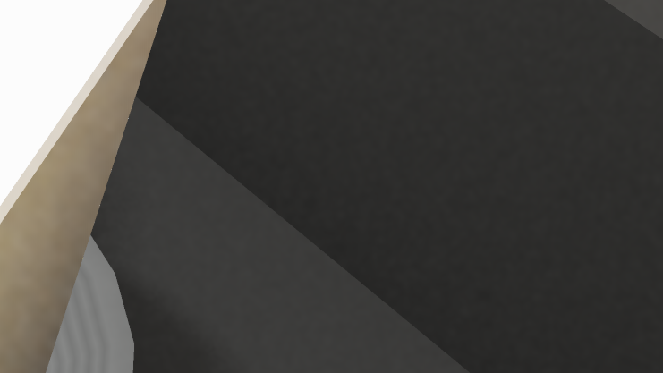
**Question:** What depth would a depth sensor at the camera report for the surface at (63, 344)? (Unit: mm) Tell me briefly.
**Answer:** It's 495 millimetres away.

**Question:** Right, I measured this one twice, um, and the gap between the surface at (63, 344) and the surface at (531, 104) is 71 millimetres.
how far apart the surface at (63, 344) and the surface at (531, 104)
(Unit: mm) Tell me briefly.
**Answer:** Straight line: 71 millimetres.

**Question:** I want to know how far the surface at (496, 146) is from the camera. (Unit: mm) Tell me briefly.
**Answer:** The camera is 495 millimetres from the surface at (496, 146).

